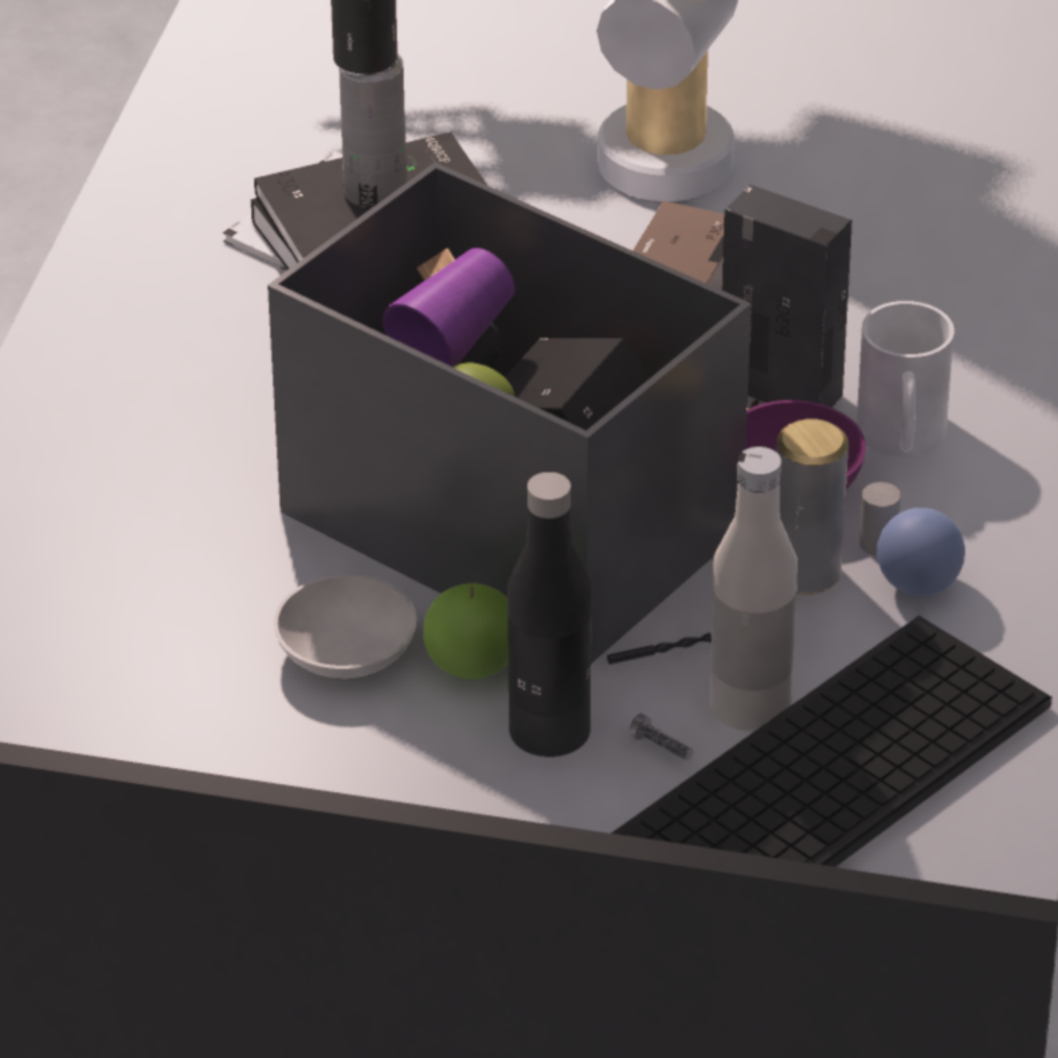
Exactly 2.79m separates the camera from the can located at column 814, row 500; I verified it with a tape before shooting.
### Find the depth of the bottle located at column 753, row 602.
2.67m

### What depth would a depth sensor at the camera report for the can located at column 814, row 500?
2.79m

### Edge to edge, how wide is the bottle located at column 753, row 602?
0.05m

